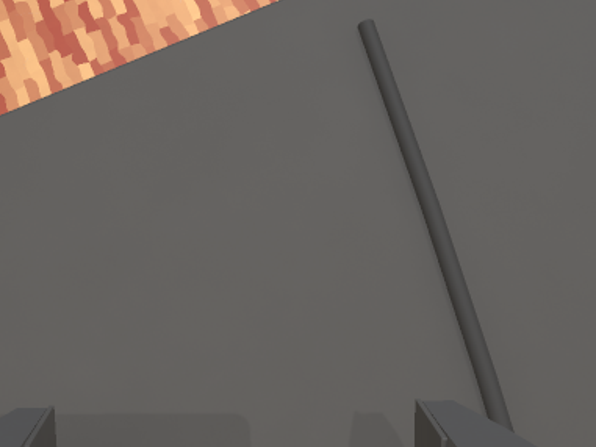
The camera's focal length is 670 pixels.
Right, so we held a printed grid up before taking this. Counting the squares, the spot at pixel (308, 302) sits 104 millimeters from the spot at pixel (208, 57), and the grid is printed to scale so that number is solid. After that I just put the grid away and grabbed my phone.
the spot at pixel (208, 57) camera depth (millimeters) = 260
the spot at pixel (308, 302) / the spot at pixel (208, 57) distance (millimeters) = 104
